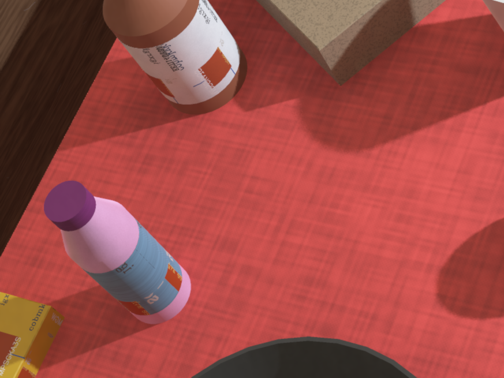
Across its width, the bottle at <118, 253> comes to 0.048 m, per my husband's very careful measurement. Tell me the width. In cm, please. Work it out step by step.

Real size = 4.8 cm, as given
No estimate is needed, so the answer is 4.8 cm.
